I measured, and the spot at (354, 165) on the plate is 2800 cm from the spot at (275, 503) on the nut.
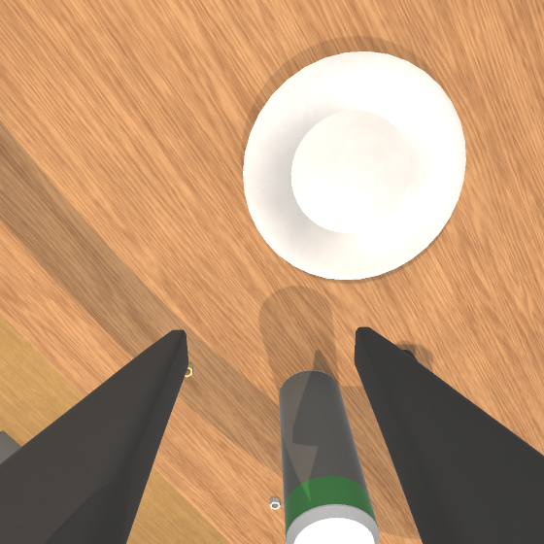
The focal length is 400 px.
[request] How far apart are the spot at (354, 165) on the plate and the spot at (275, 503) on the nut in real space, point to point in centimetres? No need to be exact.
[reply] Roughly 33 cm. The 2800 cm figure must have the wrong number or unit.
